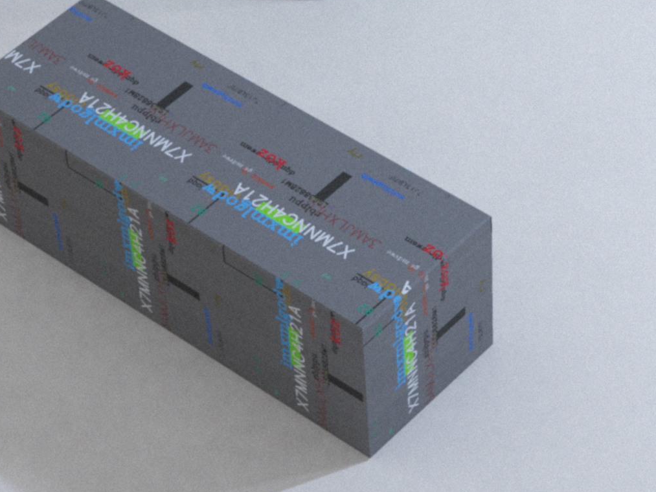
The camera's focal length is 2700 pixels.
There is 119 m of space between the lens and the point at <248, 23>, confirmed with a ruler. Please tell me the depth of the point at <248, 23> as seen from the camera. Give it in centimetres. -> That 119 m doesn't fit this picture. I'd estimate 119 cm.
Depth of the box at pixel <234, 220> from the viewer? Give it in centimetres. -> roughly 100.3 cm
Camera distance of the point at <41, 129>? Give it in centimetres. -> roughly 104.3 cm
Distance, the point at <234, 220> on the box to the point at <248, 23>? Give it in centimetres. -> roughly 20.7 cm
